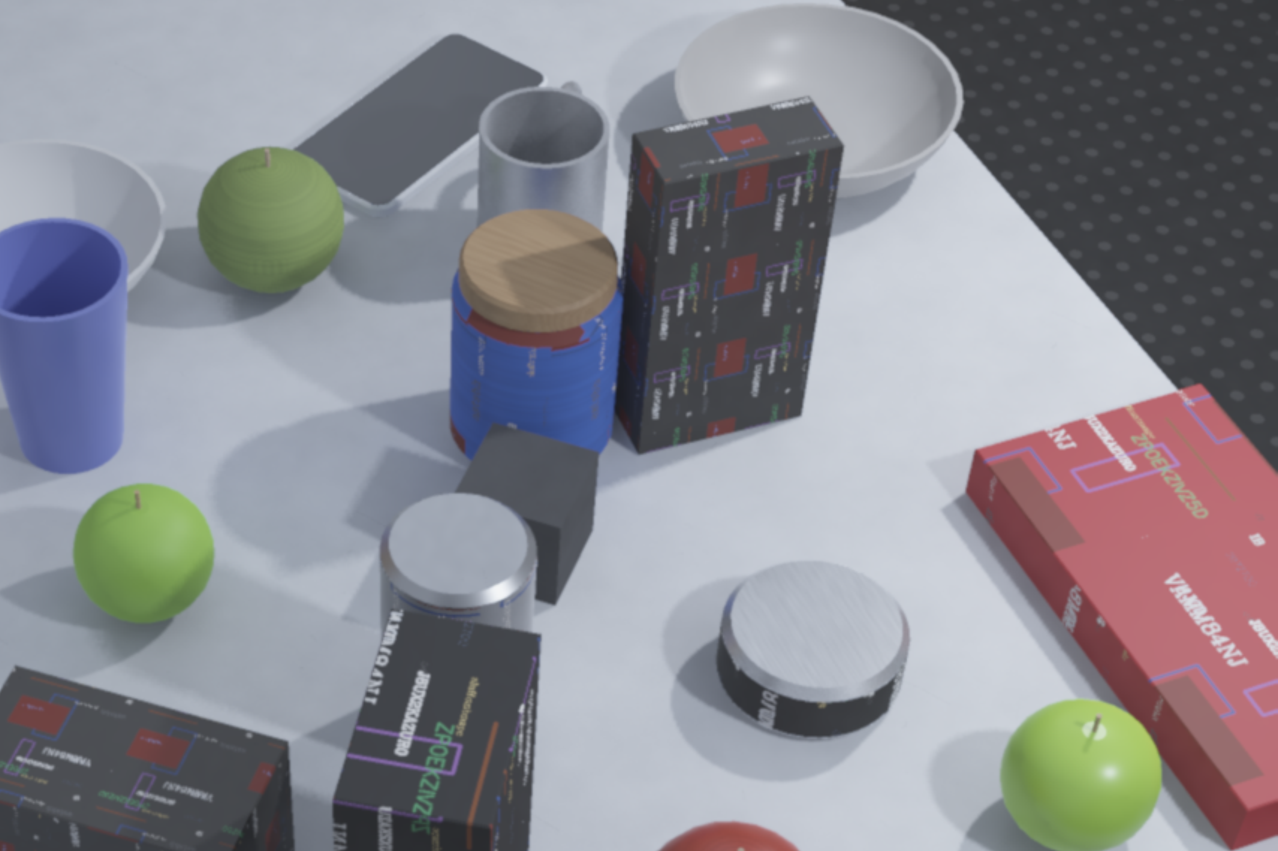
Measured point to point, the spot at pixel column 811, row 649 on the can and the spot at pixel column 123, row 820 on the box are 33 centimetres apart.
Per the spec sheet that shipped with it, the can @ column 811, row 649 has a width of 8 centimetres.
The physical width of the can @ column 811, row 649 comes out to 8 centimetres.
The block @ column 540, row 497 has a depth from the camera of 116 centimetres.
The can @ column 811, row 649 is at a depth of 112 centimetres.
